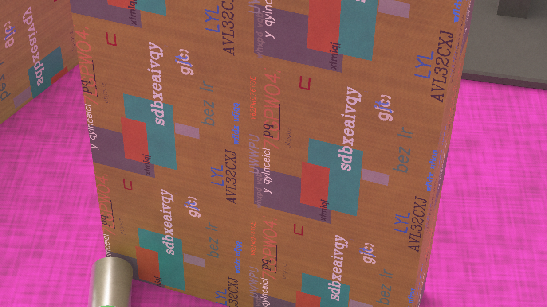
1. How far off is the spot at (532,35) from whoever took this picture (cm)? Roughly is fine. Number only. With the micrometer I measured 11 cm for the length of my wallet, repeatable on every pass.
85
